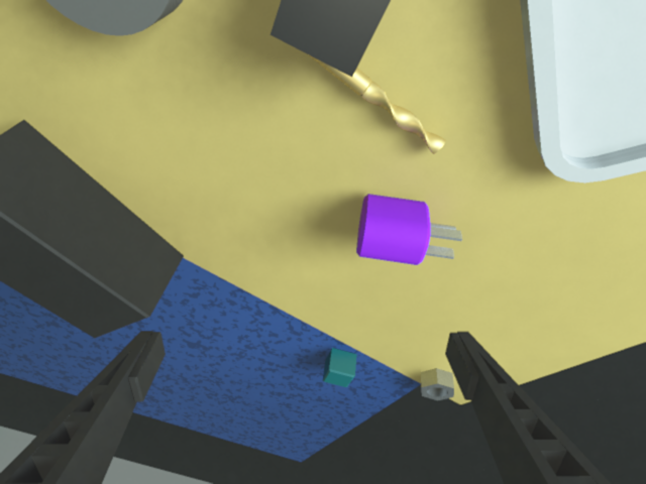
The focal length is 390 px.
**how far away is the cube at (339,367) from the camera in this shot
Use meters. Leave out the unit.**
0.305

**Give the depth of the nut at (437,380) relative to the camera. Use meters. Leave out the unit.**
0.308

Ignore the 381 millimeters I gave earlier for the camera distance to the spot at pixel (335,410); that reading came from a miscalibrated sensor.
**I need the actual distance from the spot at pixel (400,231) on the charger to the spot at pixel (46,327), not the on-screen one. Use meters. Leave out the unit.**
0.354

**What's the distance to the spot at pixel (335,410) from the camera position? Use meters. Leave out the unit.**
0.401

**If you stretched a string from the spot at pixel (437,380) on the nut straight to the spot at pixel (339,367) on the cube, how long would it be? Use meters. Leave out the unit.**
0.079

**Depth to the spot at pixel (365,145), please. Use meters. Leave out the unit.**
0.187

